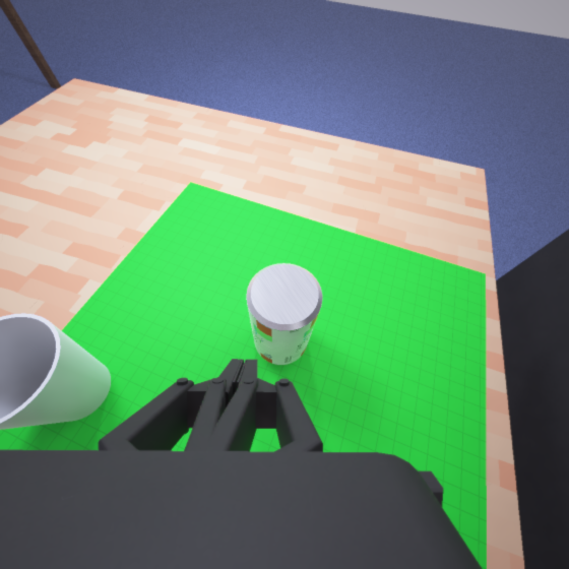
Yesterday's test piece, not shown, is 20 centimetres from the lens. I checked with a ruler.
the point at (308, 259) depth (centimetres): 39.6
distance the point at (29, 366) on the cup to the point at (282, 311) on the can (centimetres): 26.4
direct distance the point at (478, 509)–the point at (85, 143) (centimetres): 79.3
